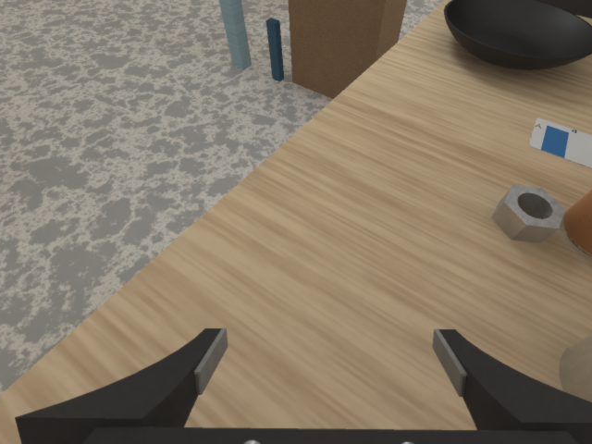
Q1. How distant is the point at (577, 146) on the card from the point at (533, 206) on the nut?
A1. 4.7 inches

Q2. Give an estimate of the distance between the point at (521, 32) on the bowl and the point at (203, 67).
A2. 82.2 inches

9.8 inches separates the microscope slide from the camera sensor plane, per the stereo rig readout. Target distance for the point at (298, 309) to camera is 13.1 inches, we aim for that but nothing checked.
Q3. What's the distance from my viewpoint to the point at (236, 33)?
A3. 73.7 inches

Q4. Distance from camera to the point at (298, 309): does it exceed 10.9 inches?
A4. no

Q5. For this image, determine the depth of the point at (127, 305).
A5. 7.8 inches

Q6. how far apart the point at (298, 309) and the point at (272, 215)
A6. 3.1 inches

